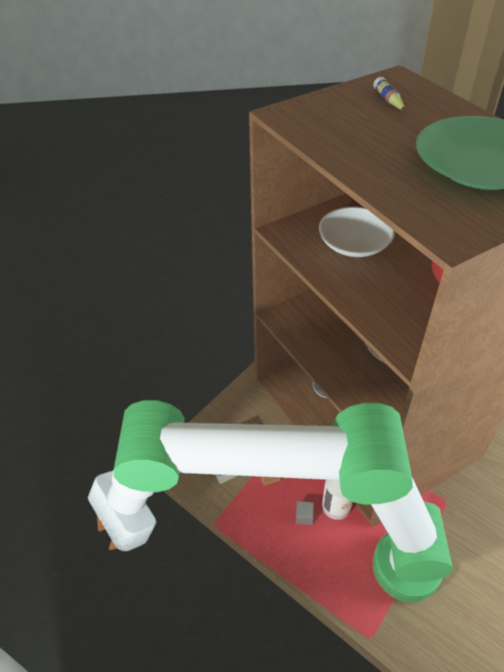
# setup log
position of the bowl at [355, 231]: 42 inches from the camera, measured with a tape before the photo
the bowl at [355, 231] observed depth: 42 inches
